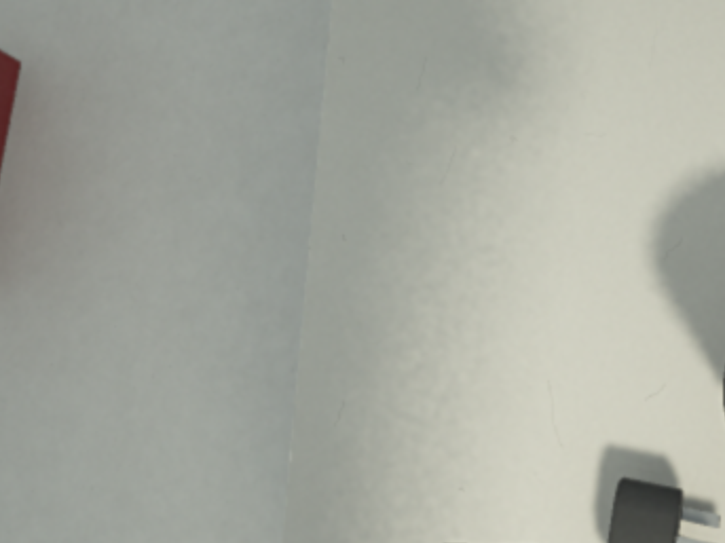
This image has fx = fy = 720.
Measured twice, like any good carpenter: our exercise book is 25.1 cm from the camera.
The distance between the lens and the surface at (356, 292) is 45.7 cm.
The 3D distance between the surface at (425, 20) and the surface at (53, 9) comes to 212.9 cm.
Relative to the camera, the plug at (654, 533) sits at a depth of 31.4 cm.
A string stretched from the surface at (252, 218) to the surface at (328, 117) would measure 125.8 cm.
